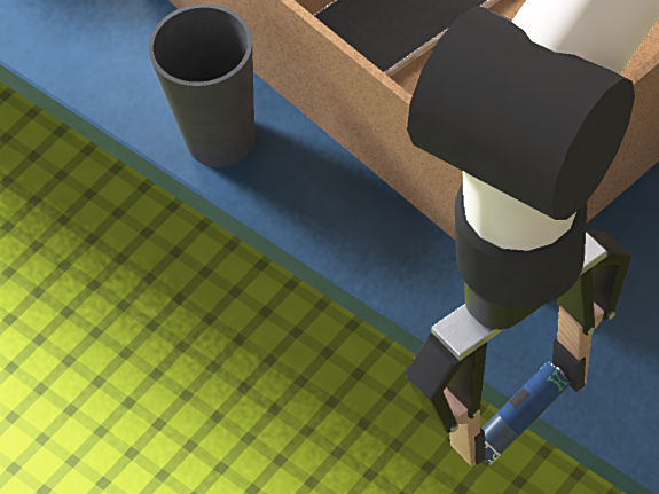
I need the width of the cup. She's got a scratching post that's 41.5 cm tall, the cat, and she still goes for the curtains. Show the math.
Depth: about 141.9 cm
Endpoints: (161, 86), (252, 84)
Apparent span = sqrt((252 - 161)^2 + (86 - 84)^2) = 91 px
Focal length: about 2130 px
True span = depth * apparent span / focal length = 141.9 * 91 / 2130 = 6.1 cm
